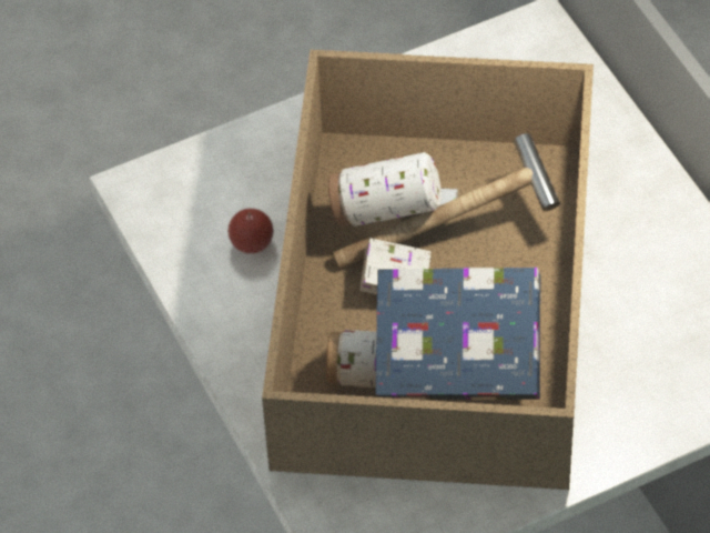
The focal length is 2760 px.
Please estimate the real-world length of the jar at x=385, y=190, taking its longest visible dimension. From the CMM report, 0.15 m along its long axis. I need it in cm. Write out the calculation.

Actual size ≈ 15.0 cm, as given
No estimate is needed, so the answer is 15.0 cm.
